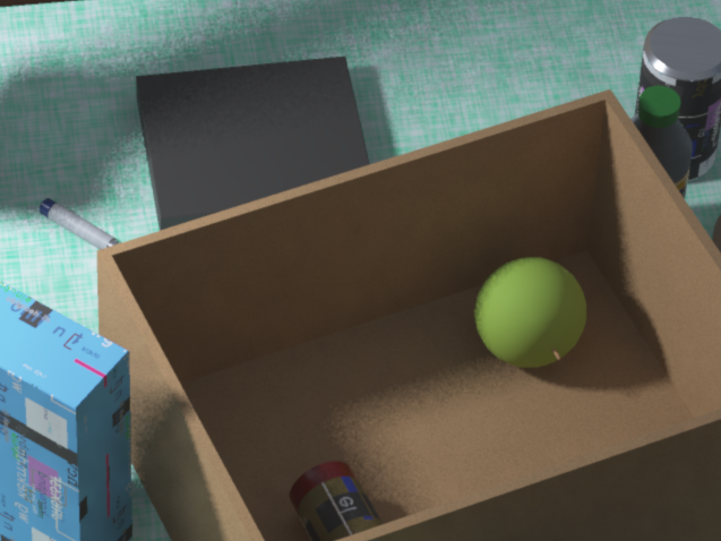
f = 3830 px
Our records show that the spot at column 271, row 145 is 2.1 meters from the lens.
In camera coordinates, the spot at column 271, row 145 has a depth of 2.1 meters.
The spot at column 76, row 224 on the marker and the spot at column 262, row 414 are 0.16 meters apart.
